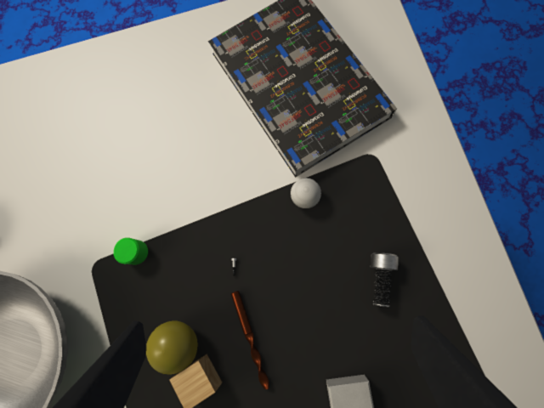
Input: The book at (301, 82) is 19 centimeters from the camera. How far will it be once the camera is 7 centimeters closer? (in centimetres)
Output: 12 centimeters.
